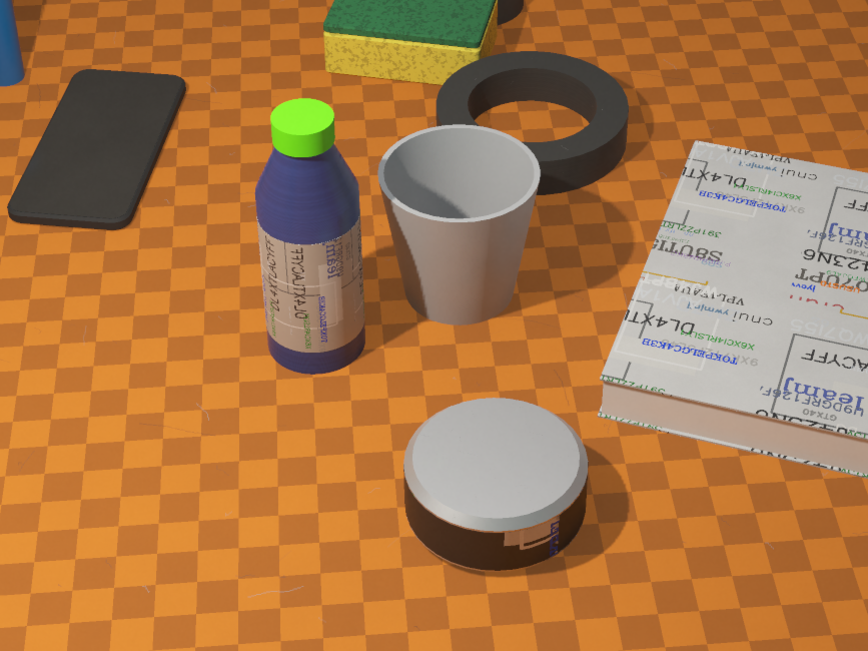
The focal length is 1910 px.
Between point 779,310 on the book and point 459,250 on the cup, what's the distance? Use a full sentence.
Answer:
A straight line from point 779,310 on the book to point 459,250 on the cup would be 16.6 centimeters long.
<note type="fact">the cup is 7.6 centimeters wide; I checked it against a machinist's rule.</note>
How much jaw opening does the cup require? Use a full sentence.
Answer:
The cup measures 7.6 centimeters across.
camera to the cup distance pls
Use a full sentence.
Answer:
The cup sits 98.3 centimeters from the camera.
